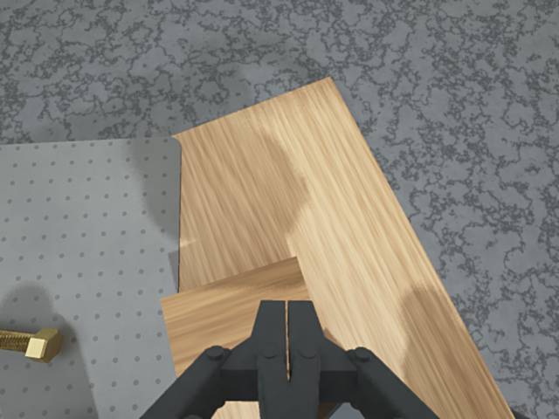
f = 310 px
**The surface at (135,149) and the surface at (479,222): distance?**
Around 122.7 cm, point to point.

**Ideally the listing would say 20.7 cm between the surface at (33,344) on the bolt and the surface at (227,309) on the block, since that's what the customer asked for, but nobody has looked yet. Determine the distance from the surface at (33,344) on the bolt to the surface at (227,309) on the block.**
Around 10.9 cm.

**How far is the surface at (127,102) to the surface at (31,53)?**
Roughly 47.9 cm in a straight line.

